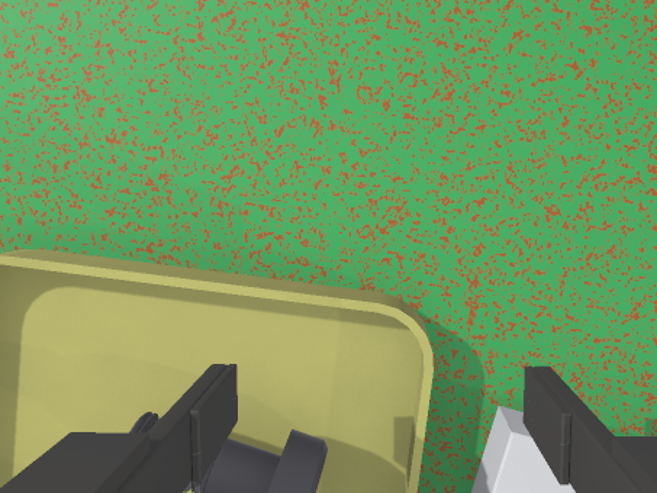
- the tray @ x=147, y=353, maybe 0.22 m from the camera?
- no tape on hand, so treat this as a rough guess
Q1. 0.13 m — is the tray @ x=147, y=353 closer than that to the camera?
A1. no

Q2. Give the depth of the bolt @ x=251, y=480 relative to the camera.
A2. 0.162 m

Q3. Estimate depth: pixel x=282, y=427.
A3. 0.188 m

